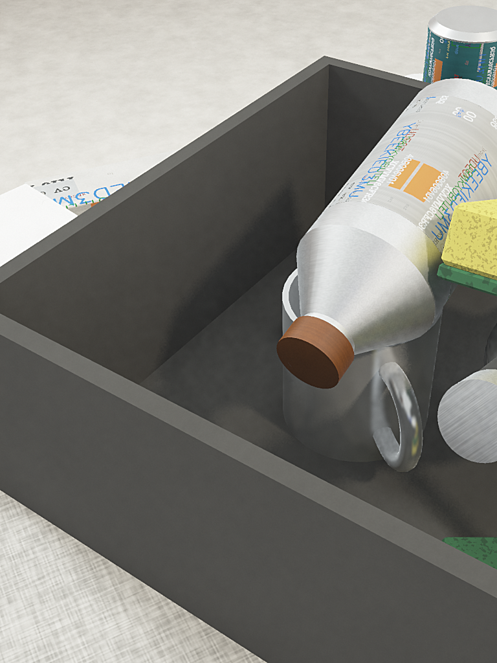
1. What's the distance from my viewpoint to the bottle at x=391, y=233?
37.6 cm
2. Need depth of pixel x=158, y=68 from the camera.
267.8 cm
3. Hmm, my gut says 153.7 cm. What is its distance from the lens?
267.8 cm
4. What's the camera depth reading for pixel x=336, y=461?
46.7 cm
